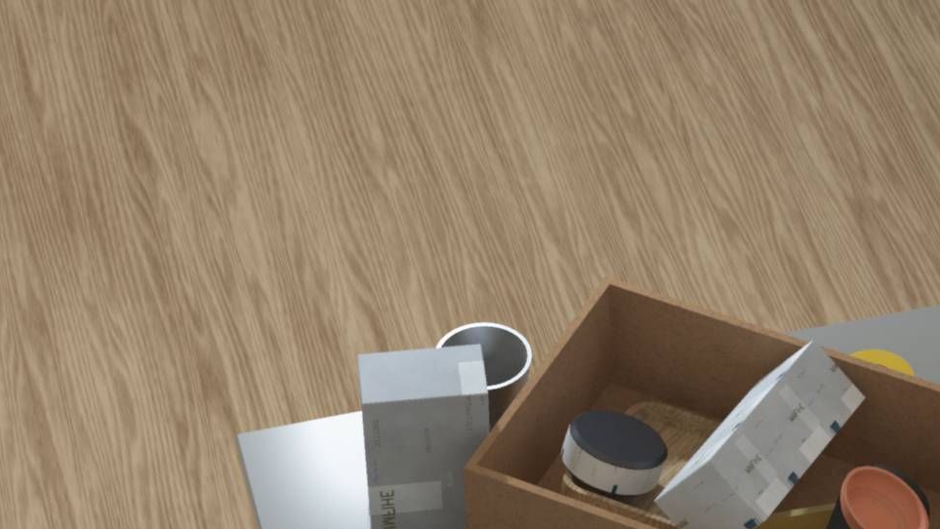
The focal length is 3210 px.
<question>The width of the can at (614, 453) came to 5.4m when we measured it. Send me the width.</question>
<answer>5.4m can't be right. It looks like about 0.08m.</answer>
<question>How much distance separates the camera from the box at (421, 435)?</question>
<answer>About 2.63m.</answer>
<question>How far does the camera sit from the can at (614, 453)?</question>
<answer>Maybe 2.63m.</answer>
